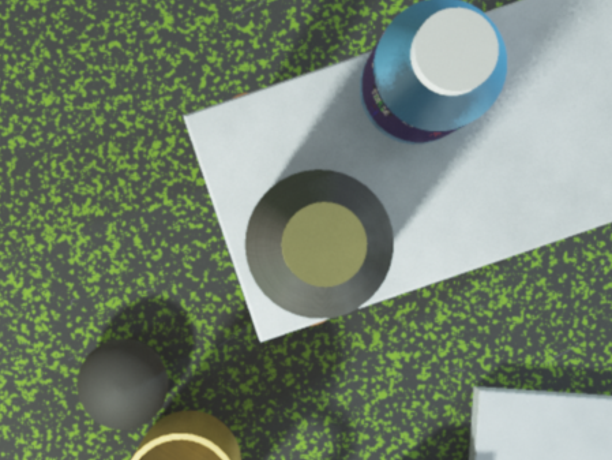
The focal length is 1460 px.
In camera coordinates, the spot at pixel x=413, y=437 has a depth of 37.1 in.
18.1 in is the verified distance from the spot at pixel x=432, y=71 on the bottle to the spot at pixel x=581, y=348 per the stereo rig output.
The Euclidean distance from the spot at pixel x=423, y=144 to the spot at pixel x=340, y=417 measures 12.8 in.
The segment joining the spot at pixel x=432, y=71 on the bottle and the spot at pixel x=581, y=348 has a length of 18.1 in.
